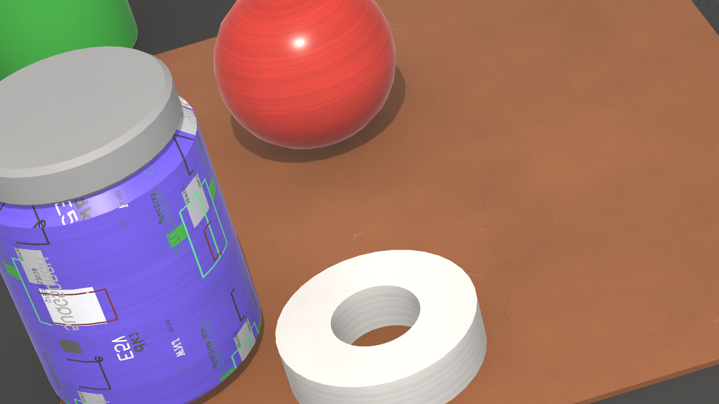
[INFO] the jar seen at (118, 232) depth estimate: 55cm
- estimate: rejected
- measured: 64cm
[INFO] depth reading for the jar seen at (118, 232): 64cm
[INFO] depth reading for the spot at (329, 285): 70.7cm
